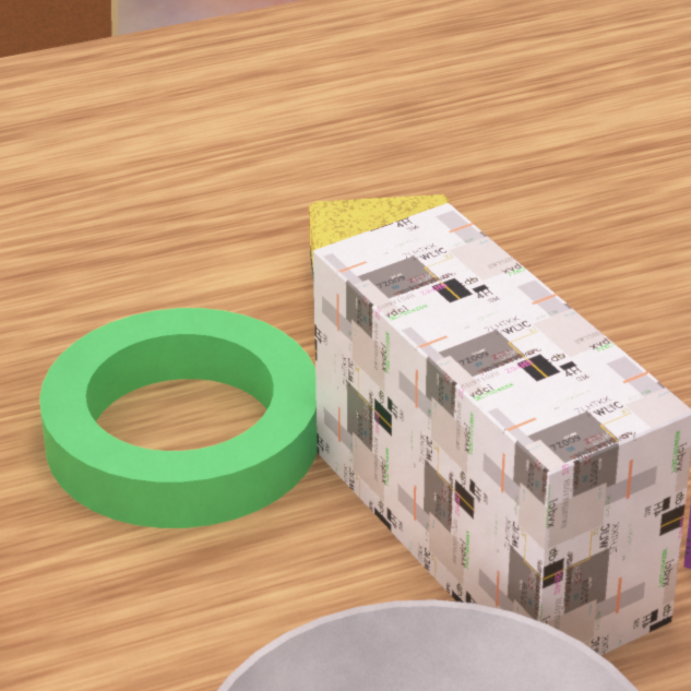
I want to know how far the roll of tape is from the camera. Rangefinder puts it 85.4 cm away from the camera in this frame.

85.4 cm

